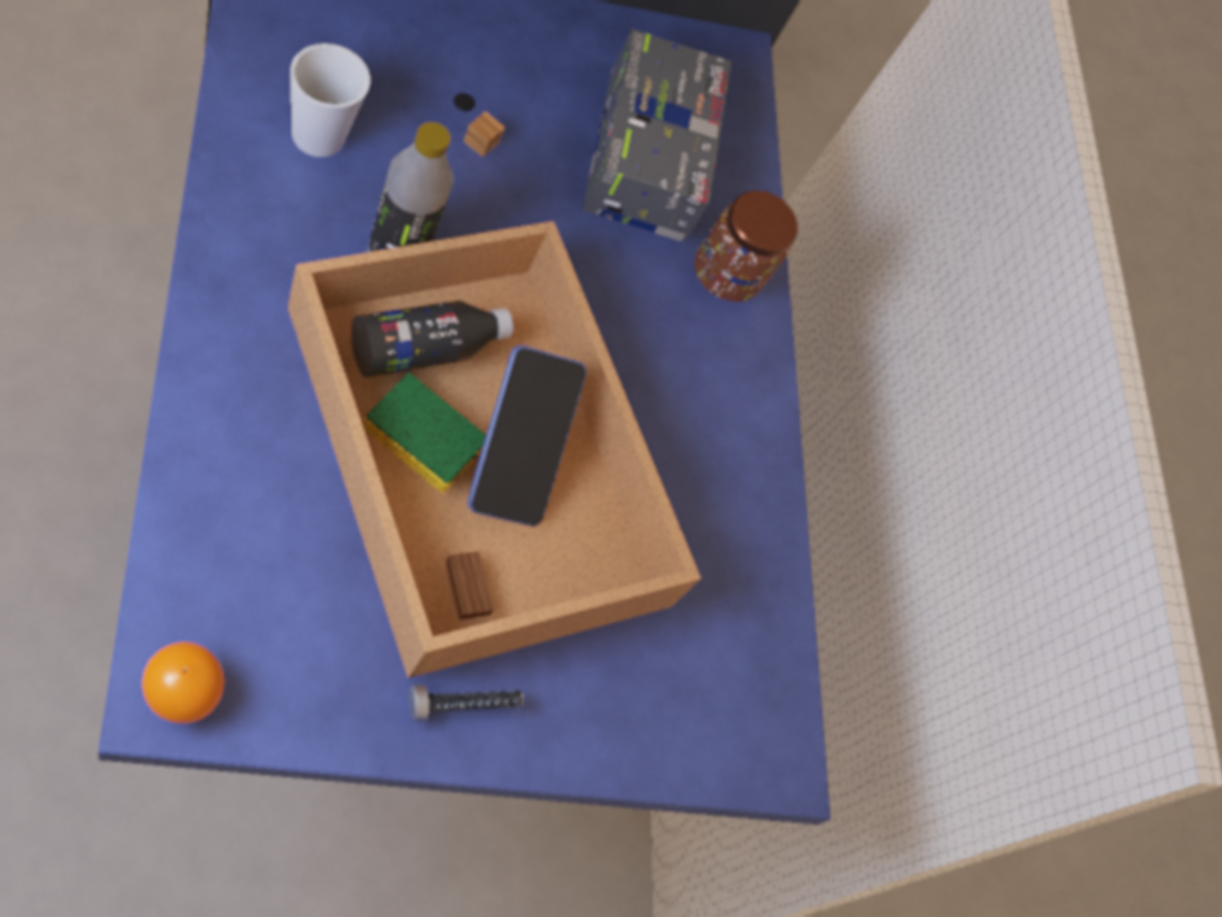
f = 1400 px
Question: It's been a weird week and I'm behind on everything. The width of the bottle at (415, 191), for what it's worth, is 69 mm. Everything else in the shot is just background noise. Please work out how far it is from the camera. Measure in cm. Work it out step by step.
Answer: True size ≈ 6.9 cm, as given
Opposite edges: (387, 182), (445, 200)
Size in pixels = √((445 − 387)² + (200 − 182)²) = 61 px
Depth = focal length × true size ÷ size in pixels = 1400 × 6.9 ÷ 61 = 158.4 cm
